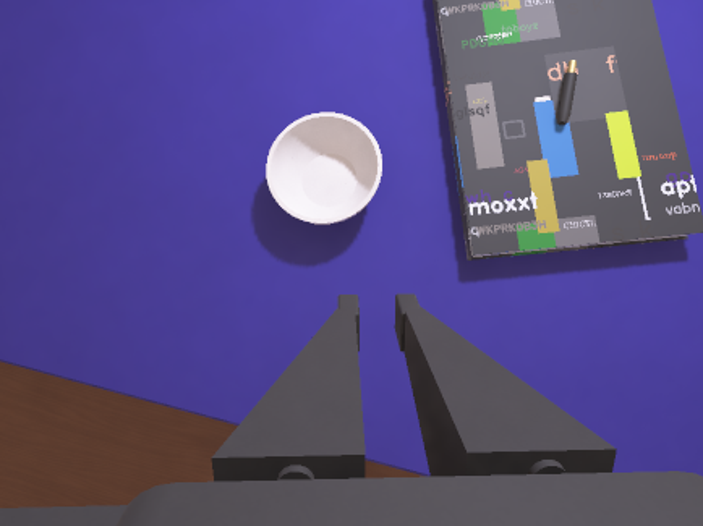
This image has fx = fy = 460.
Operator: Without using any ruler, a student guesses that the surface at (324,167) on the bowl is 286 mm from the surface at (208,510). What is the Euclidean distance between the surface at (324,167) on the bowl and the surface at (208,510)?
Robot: roughly 309 mm
